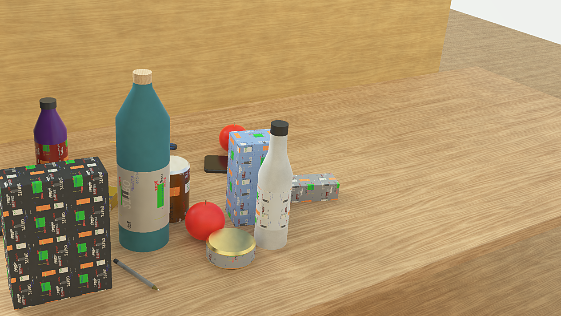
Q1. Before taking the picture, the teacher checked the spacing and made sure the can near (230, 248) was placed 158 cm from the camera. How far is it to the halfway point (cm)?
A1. 79 cm

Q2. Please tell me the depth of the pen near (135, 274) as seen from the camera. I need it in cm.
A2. 152.8 cm

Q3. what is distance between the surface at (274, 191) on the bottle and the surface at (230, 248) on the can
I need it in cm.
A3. 16.6 cm

